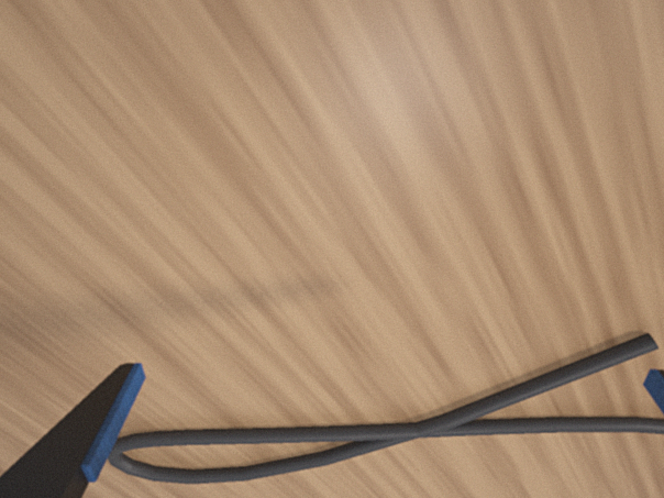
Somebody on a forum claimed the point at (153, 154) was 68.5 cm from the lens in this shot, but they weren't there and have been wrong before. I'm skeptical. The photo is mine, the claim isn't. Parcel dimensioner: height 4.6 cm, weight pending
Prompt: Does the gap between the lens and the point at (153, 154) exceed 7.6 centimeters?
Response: Yep.

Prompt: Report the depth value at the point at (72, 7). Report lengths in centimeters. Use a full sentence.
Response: The z-distance from the camera to the point at (72, 7) is 9.7 centimeters.

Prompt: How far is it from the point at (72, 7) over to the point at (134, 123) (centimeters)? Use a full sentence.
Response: The vector from the point at (72, 7) to the point at (134, 123) has a length of 2.6 centimeters.

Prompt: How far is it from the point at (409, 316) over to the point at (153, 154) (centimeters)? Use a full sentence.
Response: Going straight from the point at (409, 316) to the point at (153, 154) covers 8.9 centimeters.

